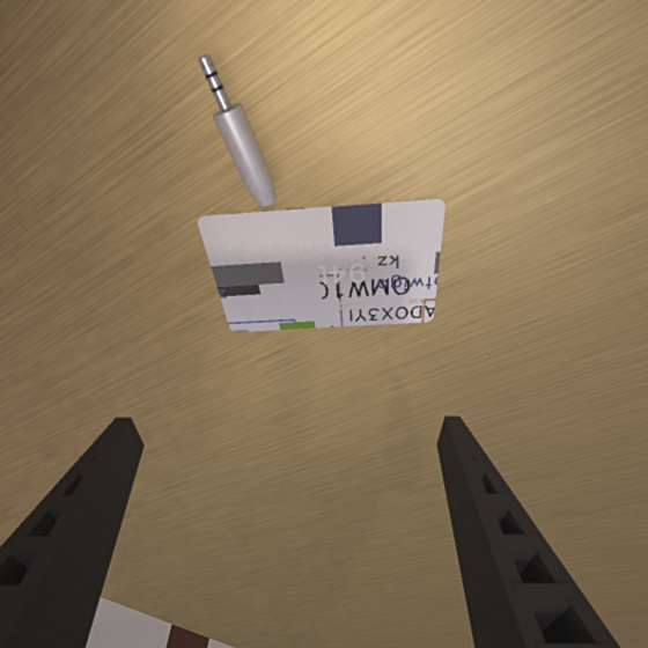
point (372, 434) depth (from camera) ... 229 mm
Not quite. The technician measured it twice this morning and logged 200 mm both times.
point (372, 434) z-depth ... 200 mm
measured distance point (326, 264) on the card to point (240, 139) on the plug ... 47 mm
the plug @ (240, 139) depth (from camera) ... 107 mm
